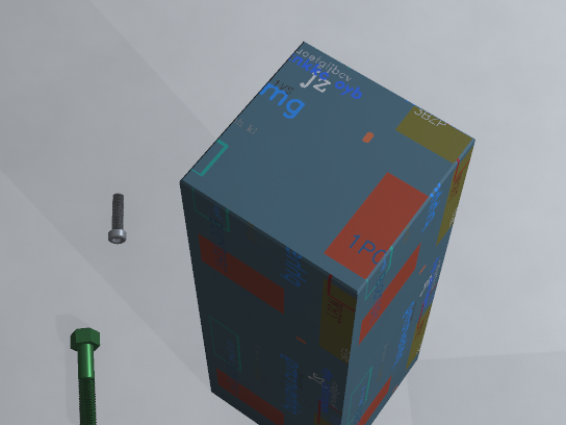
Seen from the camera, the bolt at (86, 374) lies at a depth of 55.3 centimetres.
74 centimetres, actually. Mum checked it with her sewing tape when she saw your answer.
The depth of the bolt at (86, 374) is 74 centimetres.
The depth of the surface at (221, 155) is 52.4 centimetres.
